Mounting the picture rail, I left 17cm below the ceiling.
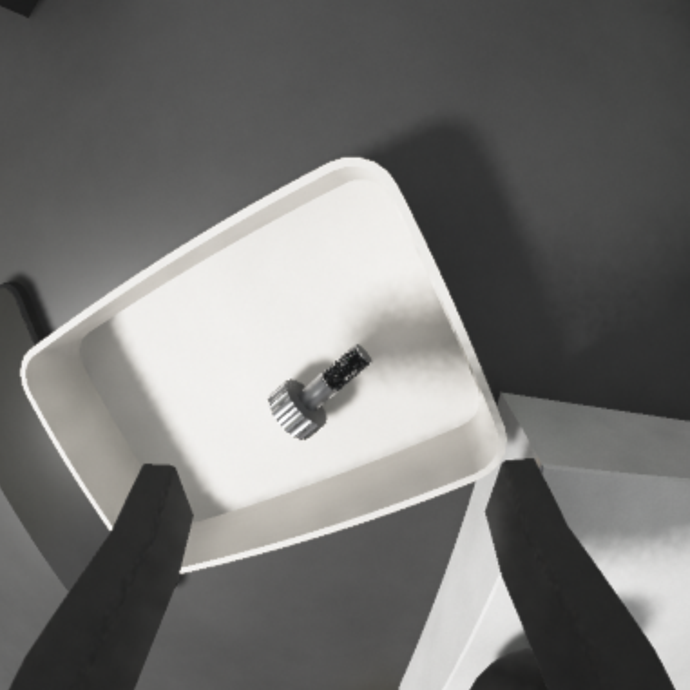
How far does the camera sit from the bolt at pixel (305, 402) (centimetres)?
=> ~14.5 cm
